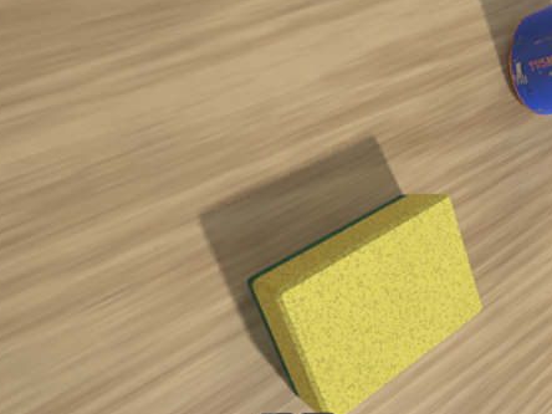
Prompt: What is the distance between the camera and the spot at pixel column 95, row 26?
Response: approximately 0.17 meters

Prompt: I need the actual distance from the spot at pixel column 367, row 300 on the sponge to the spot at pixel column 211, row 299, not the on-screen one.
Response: approximately 0.07 meters

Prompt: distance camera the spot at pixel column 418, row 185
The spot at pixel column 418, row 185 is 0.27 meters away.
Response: 0.27 meters

